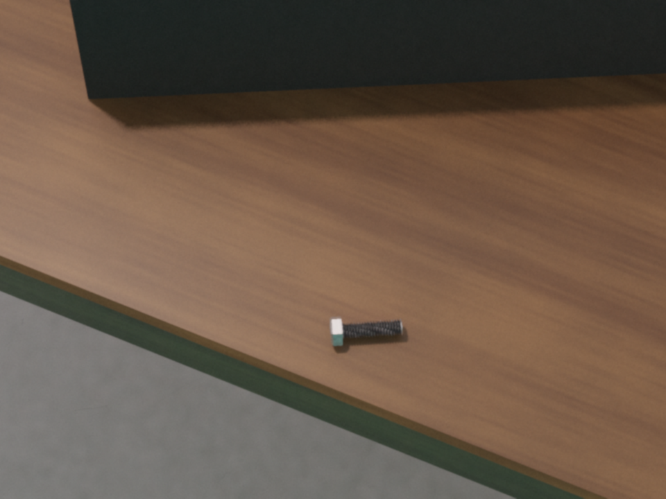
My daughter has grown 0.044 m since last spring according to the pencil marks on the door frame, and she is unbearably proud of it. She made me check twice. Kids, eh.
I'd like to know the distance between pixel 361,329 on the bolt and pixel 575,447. 0.071 m
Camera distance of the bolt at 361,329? 0.737 m
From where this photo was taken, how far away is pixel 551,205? 0.758 m
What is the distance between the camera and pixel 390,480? 1.354 m
